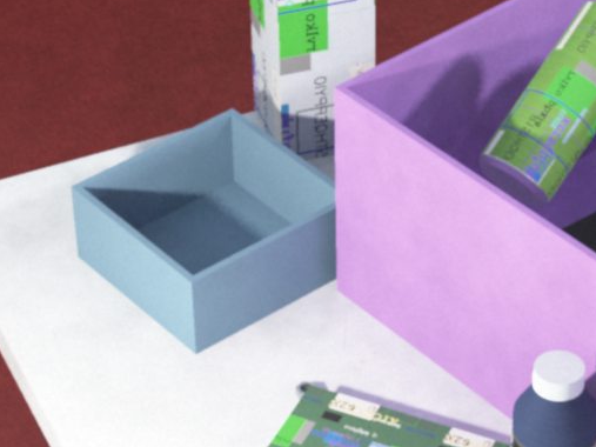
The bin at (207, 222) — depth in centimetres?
170 centimeters
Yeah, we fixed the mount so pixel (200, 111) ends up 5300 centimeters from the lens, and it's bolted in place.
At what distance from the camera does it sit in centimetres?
It looks closer to 303 centimeters, so I'd double-check that 5300 centimeters.
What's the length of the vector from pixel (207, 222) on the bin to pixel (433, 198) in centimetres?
25 centimeters
